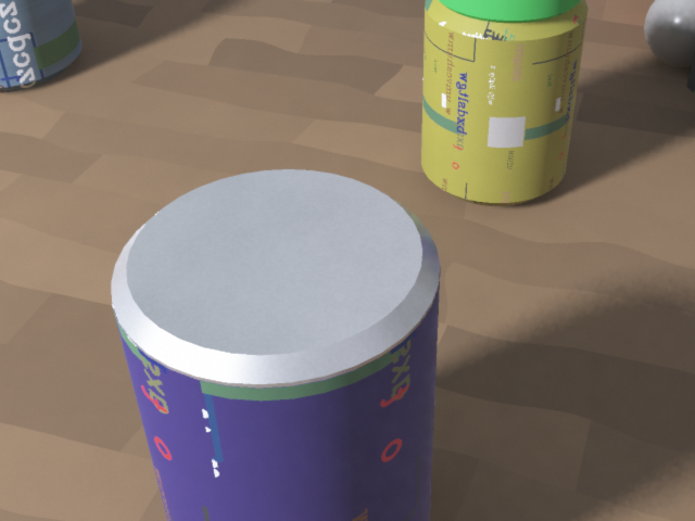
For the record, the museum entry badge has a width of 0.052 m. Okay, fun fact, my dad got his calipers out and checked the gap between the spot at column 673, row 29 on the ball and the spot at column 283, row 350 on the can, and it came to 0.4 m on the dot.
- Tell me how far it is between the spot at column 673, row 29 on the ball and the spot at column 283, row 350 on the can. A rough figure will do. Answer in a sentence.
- As the crow flies, the spot at column 673, row 29 on the ball to the spot at column 283, row 350 on the can is 0.4 m.
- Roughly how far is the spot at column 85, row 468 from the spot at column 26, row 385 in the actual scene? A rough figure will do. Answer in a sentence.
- Measured point to point, the spot at column 85, row 468 and the spot at column 26, row 385 are 0.05 m apart.
